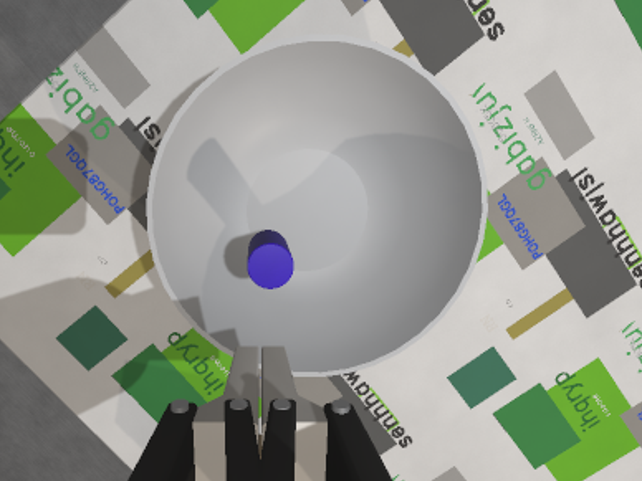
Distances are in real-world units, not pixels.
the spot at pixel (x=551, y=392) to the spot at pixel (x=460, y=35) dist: 244 mm
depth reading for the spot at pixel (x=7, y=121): 269 mm
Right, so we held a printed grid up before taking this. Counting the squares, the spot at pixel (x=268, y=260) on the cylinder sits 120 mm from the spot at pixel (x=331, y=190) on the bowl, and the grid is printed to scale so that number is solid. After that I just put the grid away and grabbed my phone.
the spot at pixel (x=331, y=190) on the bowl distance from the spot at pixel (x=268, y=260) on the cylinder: 120 mm
